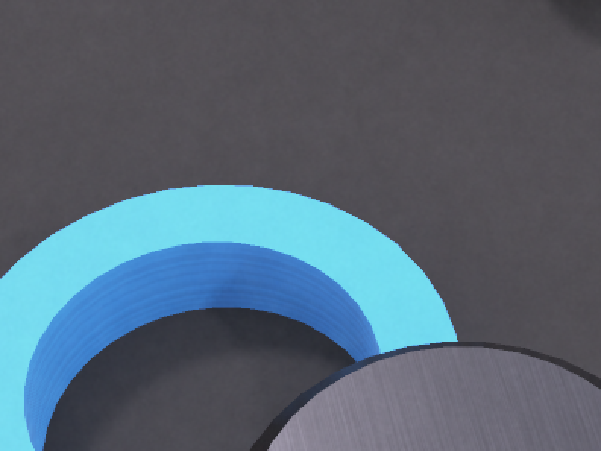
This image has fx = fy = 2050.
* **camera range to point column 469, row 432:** 31.8 centimetres
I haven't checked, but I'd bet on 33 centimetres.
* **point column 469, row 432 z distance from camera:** 31.8 centimetres
